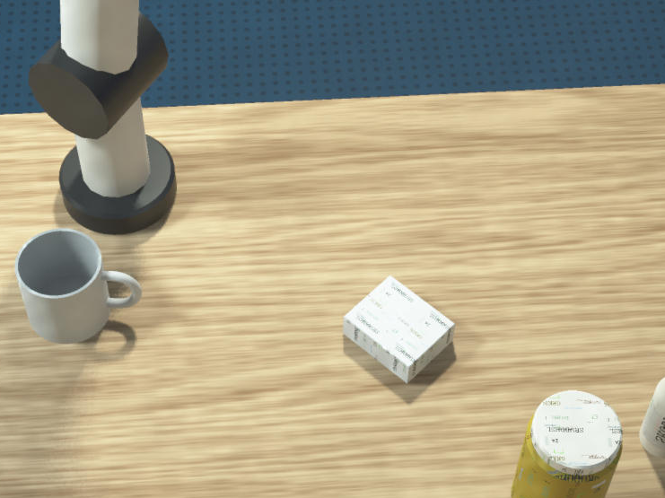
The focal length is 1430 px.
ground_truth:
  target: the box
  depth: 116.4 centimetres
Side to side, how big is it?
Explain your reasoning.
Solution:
Distance from the camera ≈ 116.4 cm (as stated)
Endpoints: (362, 300), (435, 356)
Size in the image = √((435 − 362)² + (356 − 300)²) = 92 px
Real size = distance from the camera × size in the image ÷ focal length = 116.4 × 92 ÷ 1430 = 7.5 cm
